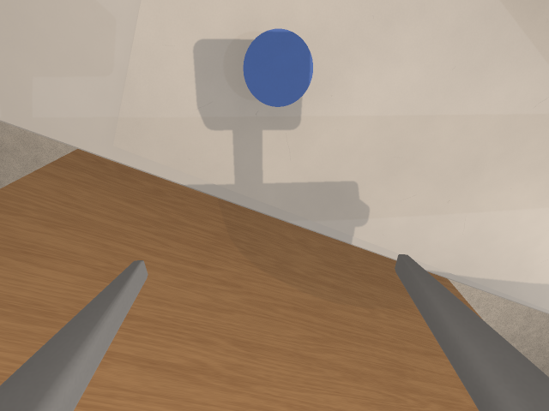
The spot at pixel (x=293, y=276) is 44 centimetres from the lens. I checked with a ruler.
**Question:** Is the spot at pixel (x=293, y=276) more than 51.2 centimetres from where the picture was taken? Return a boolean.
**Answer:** False

